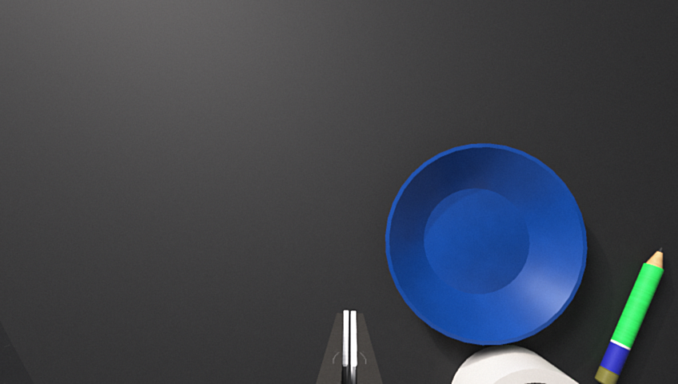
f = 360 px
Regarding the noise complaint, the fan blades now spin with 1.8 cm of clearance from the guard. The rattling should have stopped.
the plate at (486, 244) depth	30.1 cm
